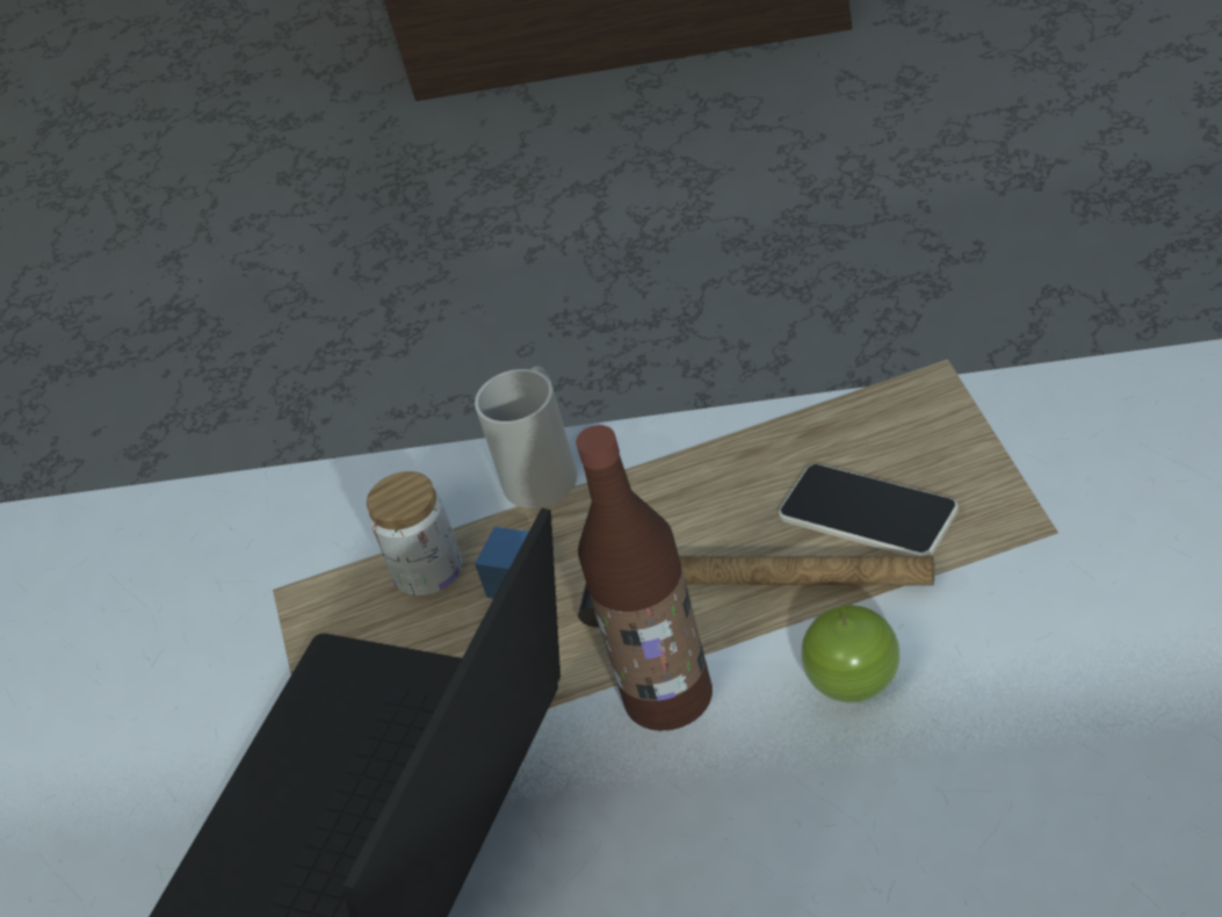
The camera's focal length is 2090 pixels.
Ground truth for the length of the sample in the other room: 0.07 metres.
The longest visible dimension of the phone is 0.15 metres.
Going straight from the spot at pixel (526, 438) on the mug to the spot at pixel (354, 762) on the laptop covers 0.33 metres.
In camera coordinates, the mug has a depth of 1.88 metres.
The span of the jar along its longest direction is 0.11 metres.
